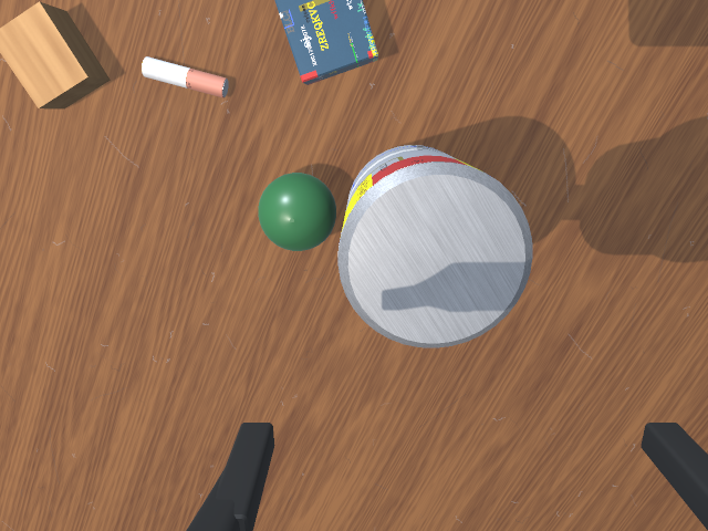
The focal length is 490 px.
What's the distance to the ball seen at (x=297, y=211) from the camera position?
24.5 centimeters
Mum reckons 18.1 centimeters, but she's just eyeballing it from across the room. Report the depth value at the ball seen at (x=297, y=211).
24.5 centimeters
